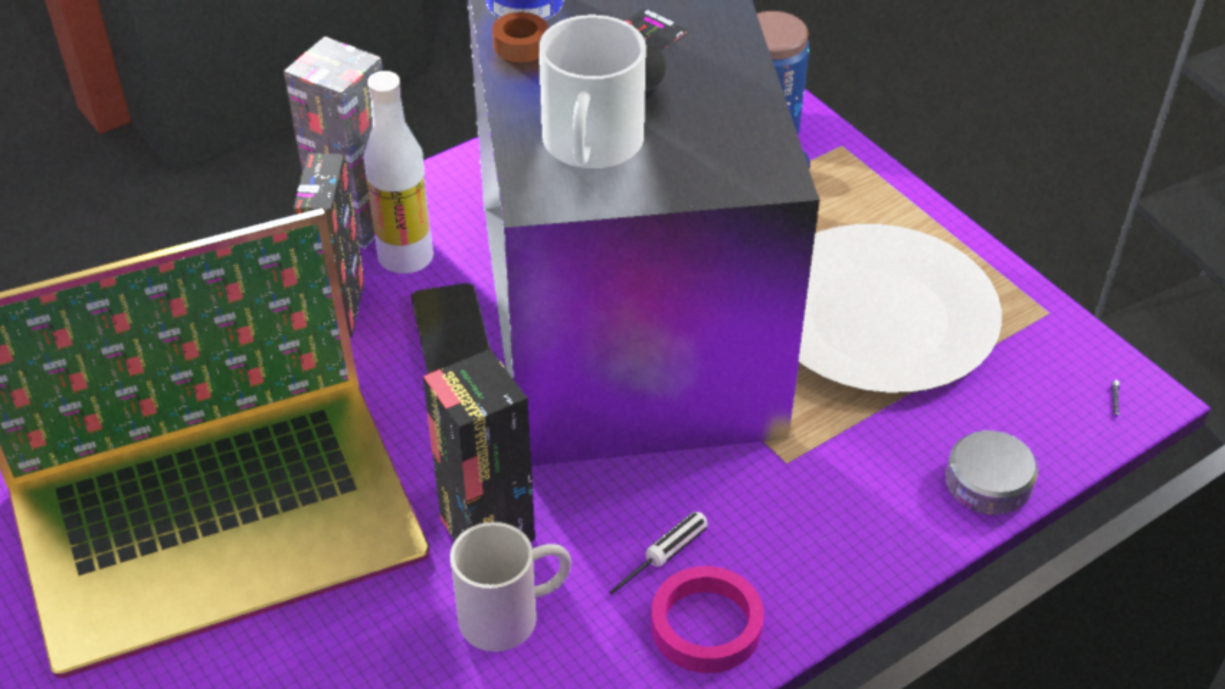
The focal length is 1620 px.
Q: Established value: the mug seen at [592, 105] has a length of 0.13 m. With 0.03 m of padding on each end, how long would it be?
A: 0.19 m
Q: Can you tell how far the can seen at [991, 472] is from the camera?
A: 1.56 m
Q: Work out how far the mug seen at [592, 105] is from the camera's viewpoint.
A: 1.36 m
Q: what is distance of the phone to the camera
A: 1.71 m
